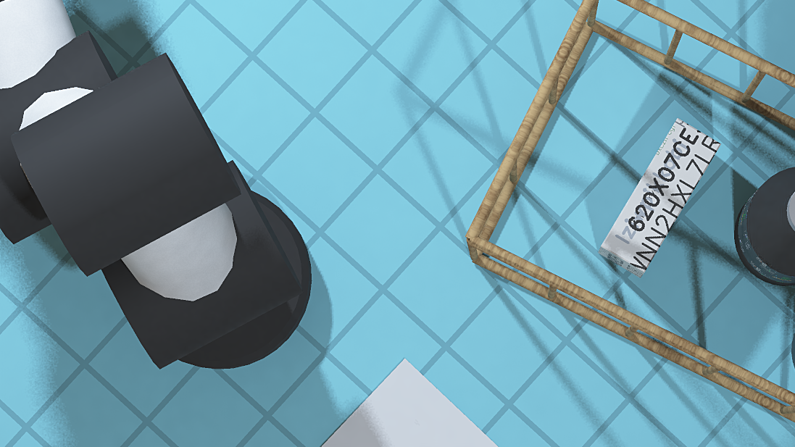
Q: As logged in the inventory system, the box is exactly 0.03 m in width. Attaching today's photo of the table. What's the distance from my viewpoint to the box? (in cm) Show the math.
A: True size ≈ 3.0 cm (as stated)
Edges: (637, 185), (680, 211)
Size in pixels = √((680 - 637)² + (211 - 185)²) = 50 px
Focal length ≈ 3610 px
Depth = focal length · true size / size in pixels = 3610 · 3.0 / 50 = 216.6 cm
